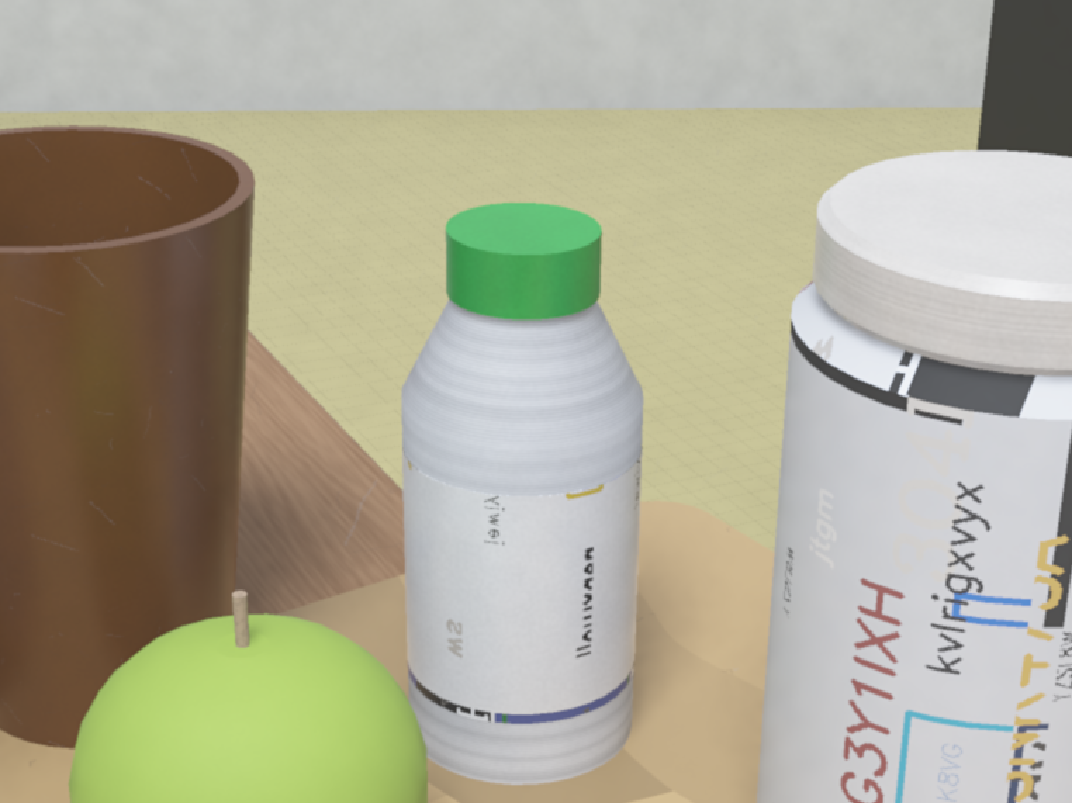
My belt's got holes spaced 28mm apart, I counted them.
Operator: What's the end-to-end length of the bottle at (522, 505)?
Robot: I'd put the bottle at (522, 505) at 119mm.
